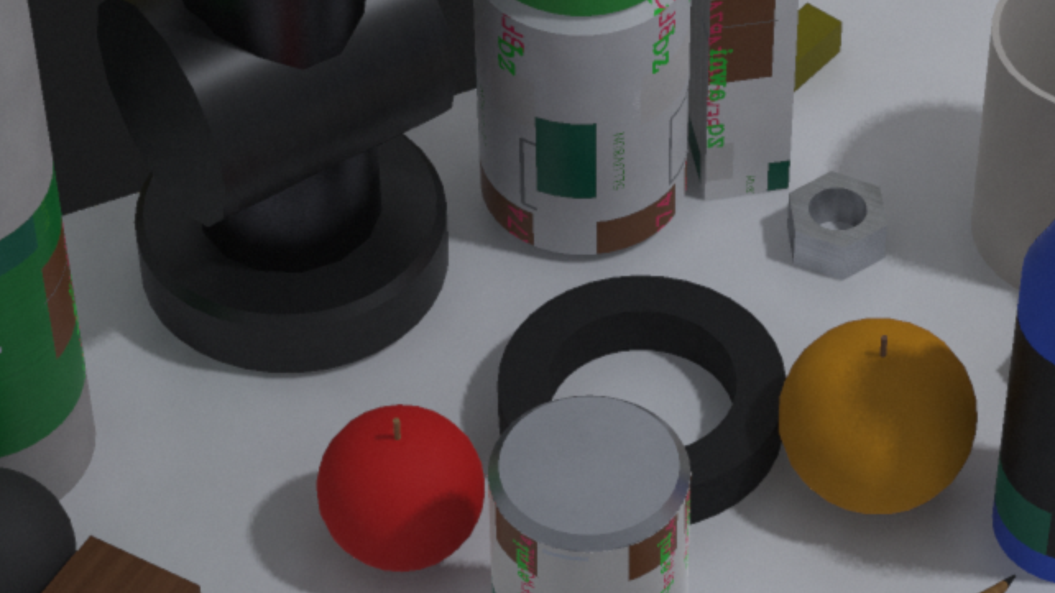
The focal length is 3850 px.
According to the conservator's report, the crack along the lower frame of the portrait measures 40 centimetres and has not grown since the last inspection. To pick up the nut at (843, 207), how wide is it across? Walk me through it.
Distance from the camera ≈ 160.0 cm
Edge pixels: (787, 225), (886, 225)
Size in pixels = 886 - 787 = 99 px
True size = distance from the camera · size in pixels / focal length = 160.0 · 99 / 3850 = 4.1 cm
